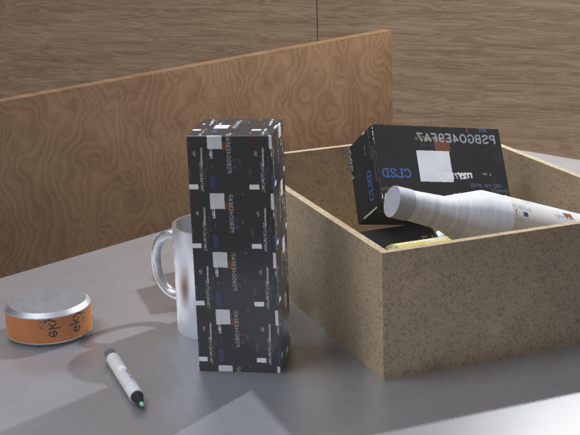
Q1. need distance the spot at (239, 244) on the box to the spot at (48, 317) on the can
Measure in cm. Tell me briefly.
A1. approx 22.6 centimeters

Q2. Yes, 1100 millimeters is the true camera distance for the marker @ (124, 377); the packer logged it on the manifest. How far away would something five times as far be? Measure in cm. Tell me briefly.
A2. That would be 550 centimeters.

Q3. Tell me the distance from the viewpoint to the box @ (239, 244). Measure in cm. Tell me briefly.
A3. Depth: 109.8 centimeters.

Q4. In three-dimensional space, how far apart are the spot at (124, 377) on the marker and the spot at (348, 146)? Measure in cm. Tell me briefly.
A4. Straight line: 47.5 centimeters.

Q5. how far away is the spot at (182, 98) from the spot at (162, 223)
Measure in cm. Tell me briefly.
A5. I get 17.9 centimeters.

